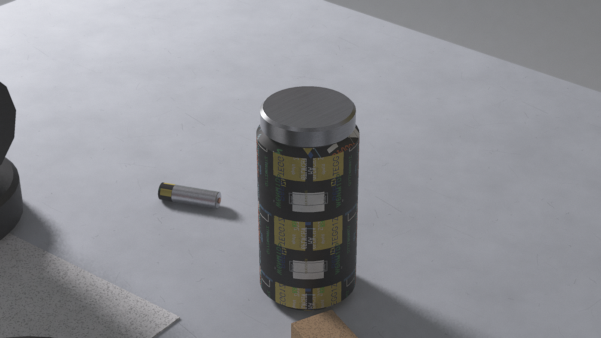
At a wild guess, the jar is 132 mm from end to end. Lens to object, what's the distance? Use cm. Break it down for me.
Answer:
Physical span ≈ 15.7 cm
Edge pixels: (308, 86), (308, 310)
Apparent span = 310 - 86 = 224 px
Focal length ≈ 1220 px
Distance = focal length * physical span / apparent span = 1220 * 15.7 / 224 = 85.5 cm
